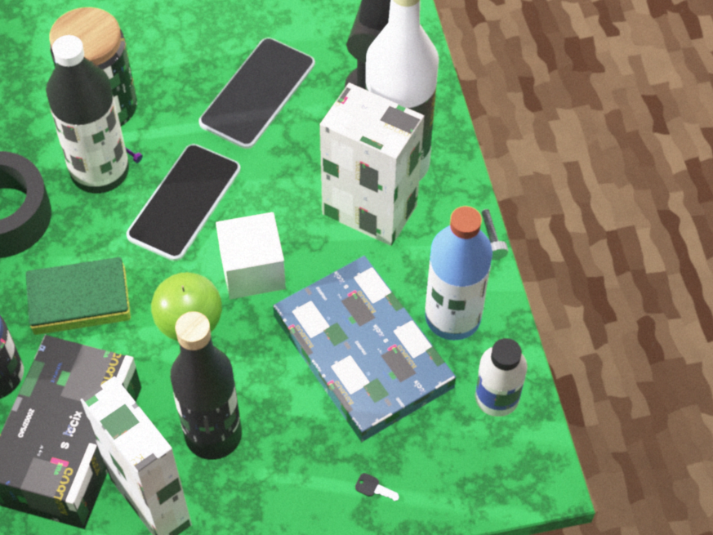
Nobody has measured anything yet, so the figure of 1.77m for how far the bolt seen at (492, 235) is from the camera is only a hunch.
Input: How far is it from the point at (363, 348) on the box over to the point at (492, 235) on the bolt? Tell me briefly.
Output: About 0.21m, straight-line.
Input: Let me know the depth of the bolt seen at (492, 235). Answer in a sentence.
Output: The depth is 1.57m.
